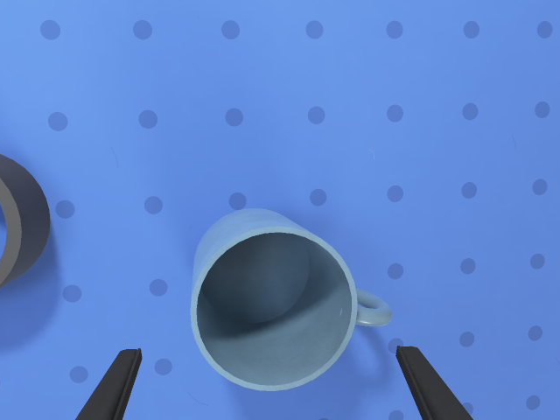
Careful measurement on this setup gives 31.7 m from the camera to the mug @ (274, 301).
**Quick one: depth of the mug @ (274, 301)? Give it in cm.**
31.7 m can't be right. It looks like about 31.7 cm.

